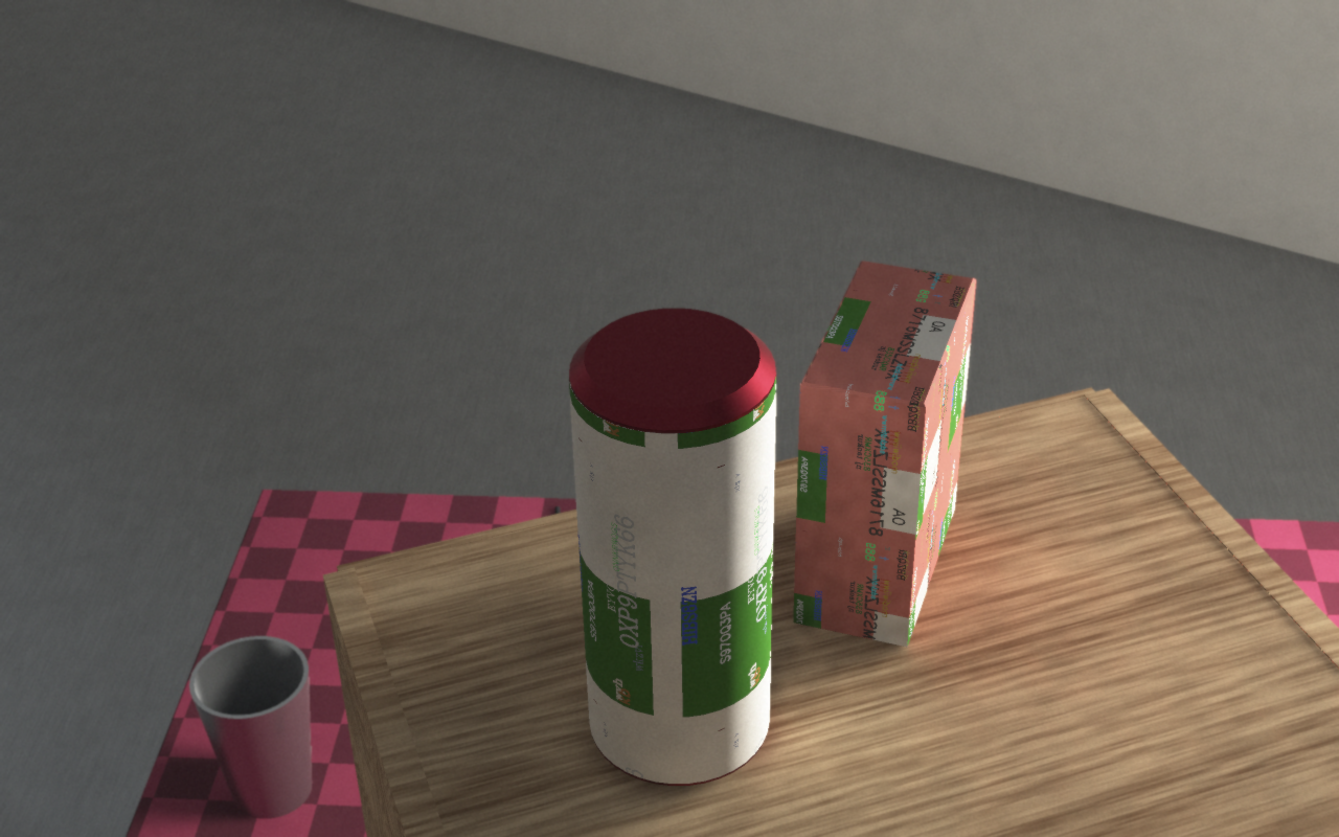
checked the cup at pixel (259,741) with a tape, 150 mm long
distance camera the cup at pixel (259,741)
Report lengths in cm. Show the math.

Actual size ≈ 15.0 cm (from the question)
Edge pixels: (247, 637), (253, 816)
Size in pixels = √((253 - 247)² + (816 - 637)²) = 179 px
Focal length ≈ 1870 px
Depth = focal length × actual size / size in pixels = 1870 × 15.0 / 179 = 156.7 cm
